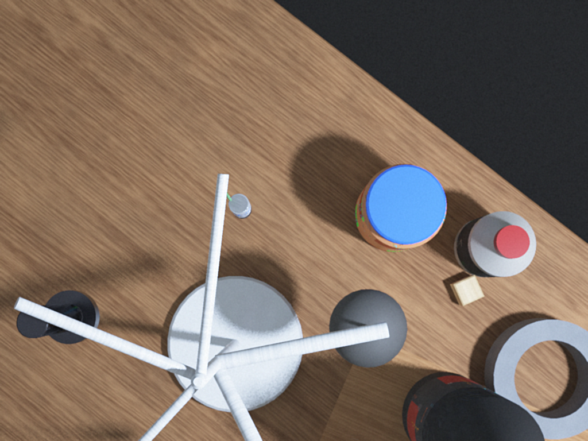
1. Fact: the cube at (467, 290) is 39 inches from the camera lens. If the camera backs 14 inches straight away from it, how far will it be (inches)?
53 inches
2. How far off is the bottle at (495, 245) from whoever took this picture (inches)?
~34.9 inches
